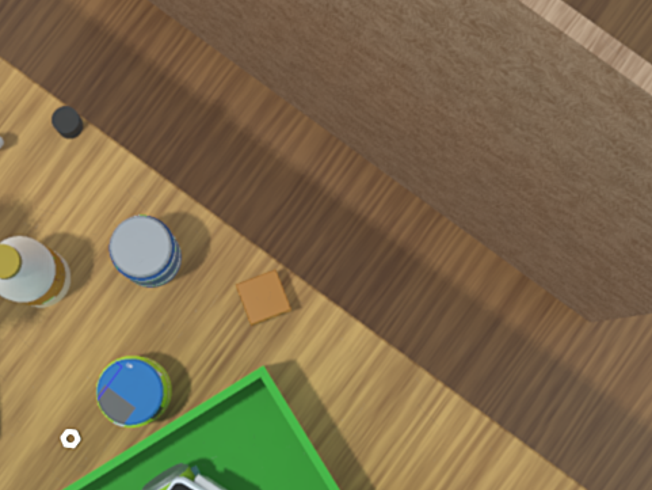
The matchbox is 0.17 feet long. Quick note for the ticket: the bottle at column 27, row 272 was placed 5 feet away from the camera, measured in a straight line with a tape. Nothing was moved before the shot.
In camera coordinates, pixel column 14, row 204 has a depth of 5.7 feet.
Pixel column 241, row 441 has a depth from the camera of 5.7 feet.
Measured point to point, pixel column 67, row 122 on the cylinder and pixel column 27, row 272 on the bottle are 0.8 feet apart.
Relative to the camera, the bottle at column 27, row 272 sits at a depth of 5 feet.
